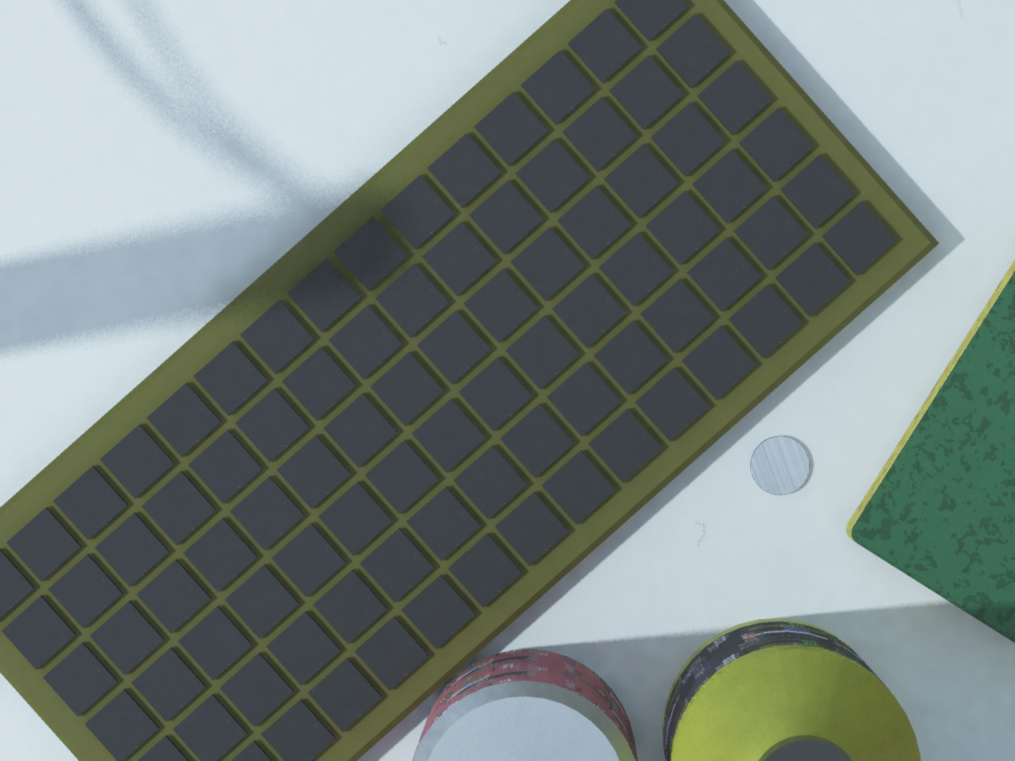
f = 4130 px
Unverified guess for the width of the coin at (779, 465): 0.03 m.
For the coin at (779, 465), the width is 0.02 m.
